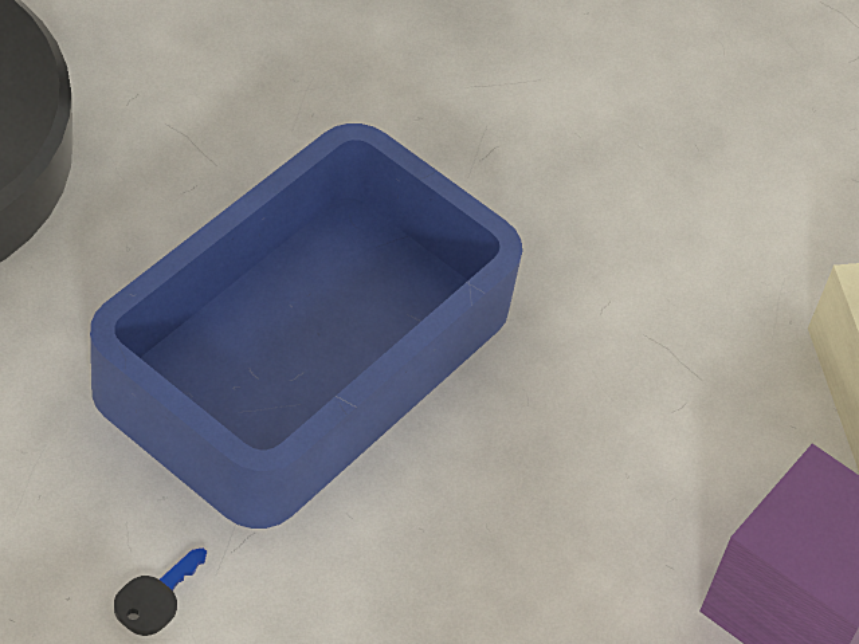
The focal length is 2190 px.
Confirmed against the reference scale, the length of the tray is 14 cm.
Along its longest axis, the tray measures 14 cm.
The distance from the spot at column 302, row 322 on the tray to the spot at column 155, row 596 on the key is 11.7 cm.
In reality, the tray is 9.1 cm wide.
